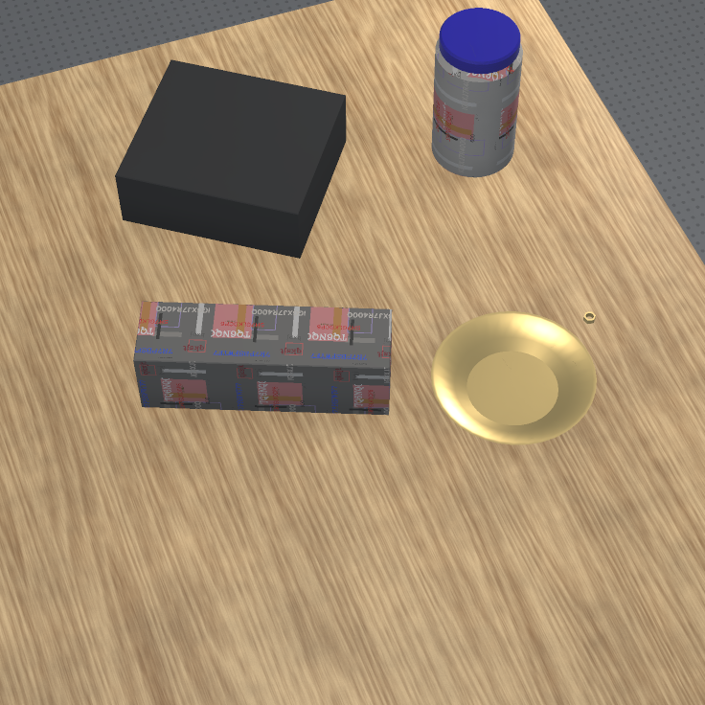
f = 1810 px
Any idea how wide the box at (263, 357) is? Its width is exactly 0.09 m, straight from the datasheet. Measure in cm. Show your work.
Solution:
Physical size = 9.0 cm (as stated)
There's nothing to calculate: the width is 9.0 cm.
